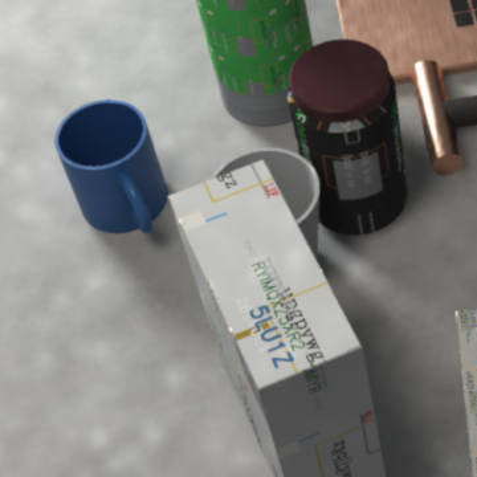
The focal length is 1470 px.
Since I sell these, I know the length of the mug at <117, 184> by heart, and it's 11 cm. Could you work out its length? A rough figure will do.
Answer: 11 cm
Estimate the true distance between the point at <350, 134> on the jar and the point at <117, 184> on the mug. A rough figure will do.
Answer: ~21 cm
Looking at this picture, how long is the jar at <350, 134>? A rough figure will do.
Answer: ~16 cm
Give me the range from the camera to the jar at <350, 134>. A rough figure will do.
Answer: ~109 cm
